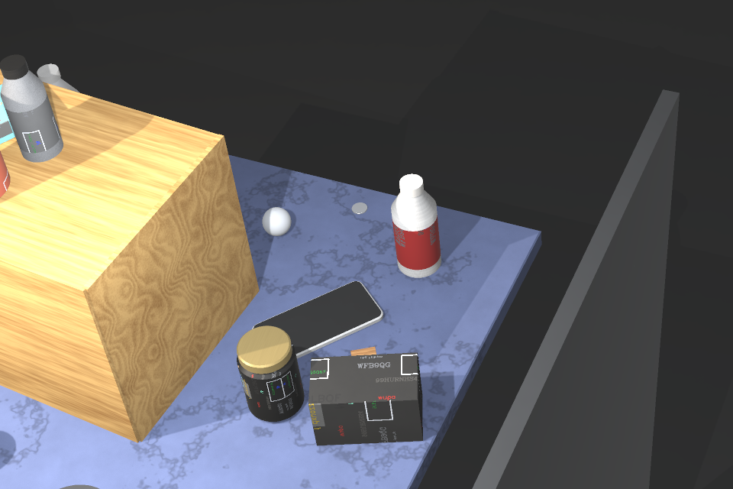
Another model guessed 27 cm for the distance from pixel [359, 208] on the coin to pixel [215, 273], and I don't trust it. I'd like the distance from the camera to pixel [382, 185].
About 299 cm.
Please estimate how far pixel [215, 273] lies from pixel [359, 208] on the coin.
About 29 cm.
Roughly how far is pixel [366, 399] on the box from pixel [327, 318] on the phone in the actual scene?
About 21 cm.
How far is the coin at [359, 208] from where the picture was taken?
About 193 cm.
